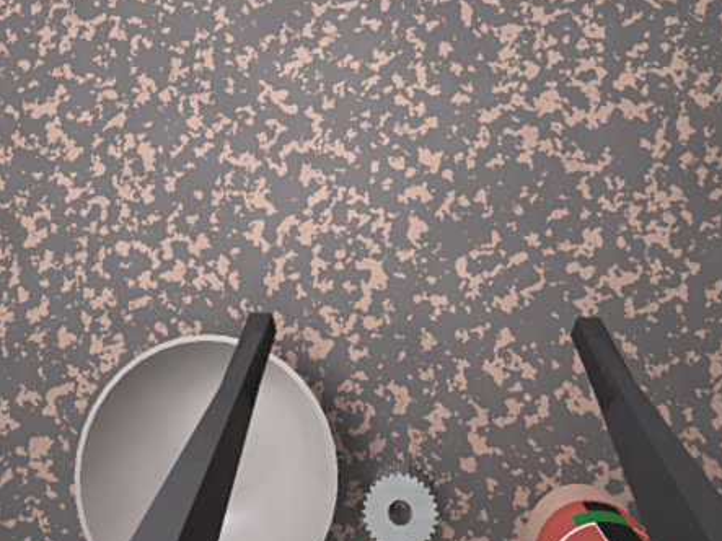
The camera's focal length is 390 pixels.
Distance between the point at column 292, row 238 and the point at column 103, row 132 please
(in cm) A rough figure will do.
15 centimeters
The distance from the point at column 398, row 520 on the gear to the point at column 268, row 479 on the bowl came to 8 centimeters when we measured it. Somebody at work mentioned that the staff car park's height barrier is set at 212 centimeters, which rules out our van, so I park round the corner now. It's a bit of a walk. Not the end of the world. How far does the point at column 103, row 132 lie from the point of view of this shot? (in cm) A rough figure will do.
27 centimeters
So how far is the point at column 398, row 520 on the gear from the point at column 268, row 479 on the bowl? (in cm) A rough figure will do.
8 centimeters
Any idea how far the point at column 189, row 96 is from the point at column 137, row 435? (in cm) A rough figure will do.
21 centimeters
